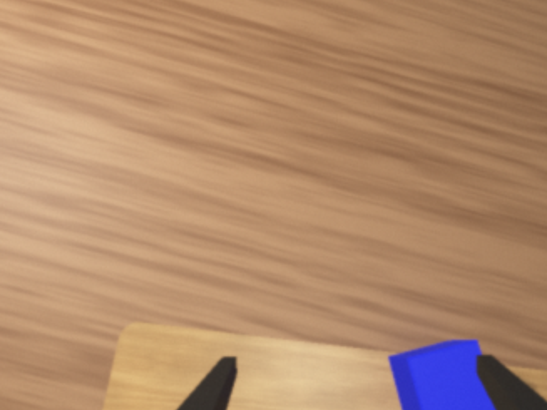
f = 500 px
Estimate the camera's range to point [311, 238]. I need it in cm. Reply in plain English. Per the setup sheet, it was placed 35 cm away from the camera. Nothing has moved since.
Using the given value, 35 cm.
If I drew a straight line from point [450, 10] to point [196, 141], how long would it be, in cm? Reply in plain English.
It comes to 23.9 cm.
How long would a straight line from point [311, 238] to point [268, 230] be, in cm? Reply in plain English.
3.1 cm
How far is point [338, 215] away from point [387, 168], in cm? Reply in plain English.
I get 5.2 cm.
